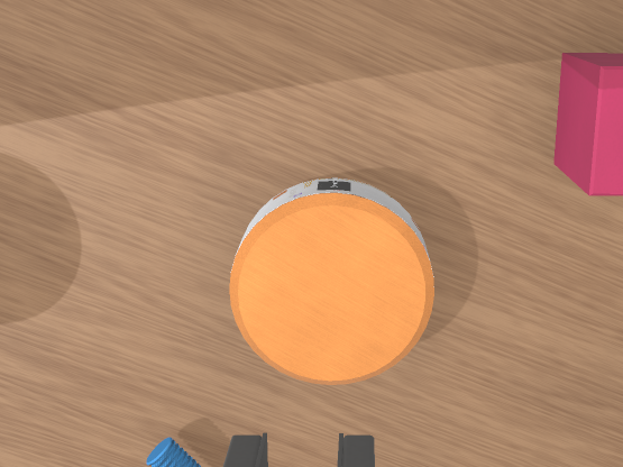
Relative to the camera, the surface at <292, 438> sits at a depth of 40.5 centimetres.
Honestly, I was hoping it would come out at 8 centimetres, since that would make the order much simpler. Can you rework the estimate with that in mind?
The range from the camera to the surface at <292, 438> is 40.5 centimetres.
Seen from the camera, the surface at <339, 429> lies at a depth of 40.3 centimetres.
